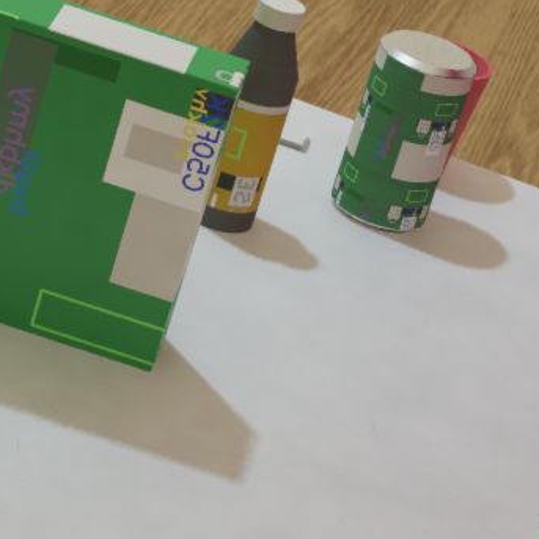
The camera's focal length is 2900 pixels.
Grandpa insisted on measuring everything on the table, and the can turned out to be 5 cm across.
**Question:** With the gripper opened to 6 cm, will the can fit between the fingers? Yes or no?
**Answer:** yes

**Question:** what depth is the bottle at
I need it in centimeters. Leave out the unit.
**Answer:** 142

